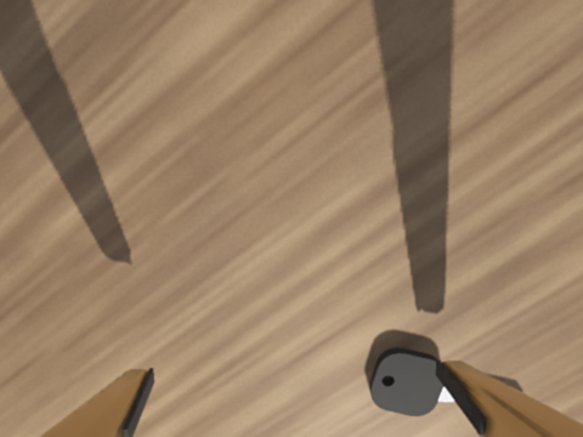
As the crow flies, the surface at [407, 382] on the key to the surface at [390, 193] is 6 cm.
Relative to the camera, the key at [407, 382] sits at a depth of 13.5 cm.
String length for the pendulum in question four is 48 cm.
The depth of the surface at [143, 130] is 11.8 cm.
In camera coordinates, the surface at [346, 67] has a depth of 11.4 cm.
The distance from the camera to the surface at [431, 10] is 11 cm.
